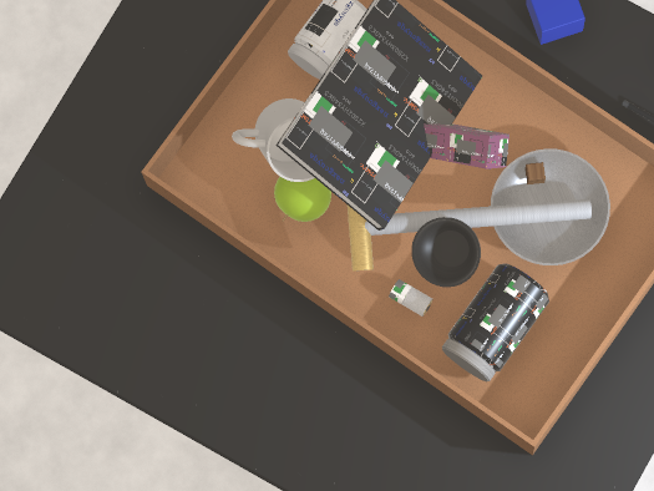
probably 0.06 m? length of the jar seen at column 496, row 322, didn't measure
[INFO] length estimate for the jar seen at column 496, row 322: 0.14 m
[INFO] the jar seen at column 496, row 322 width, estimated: 0.08 m
